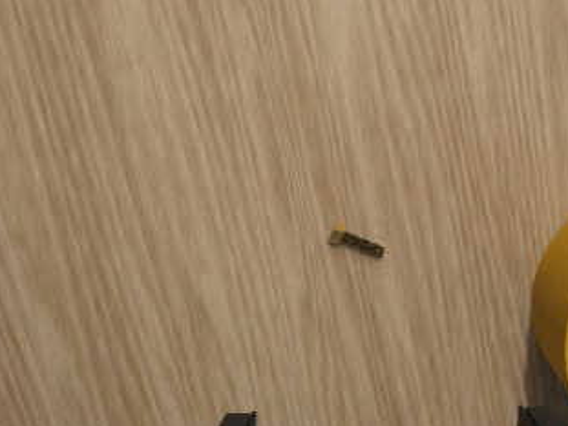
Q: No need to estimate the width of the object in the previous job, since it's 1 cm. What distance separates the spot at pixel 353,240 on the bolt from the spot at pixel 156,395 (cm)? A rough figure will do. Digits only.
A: 12
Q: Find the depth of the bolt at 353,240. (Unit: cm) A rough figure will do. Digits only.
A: 31
